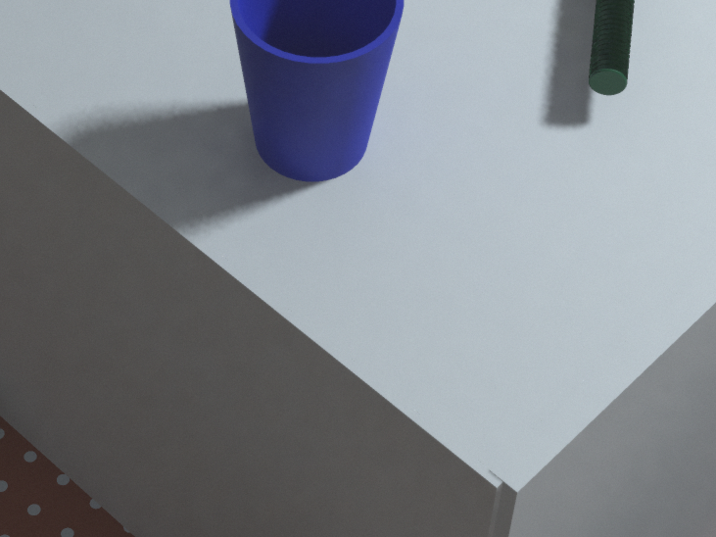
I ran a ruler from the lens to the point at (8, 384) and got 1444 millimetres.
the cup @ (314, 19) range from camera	1125 millimetres.
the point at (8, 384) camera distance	1444 millimetres.
